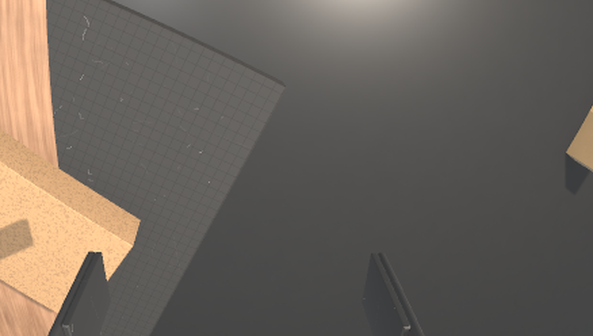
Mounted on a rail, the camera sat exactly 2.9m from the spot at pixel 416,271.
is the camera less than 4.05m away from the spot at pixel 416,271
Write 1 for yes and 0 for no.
1
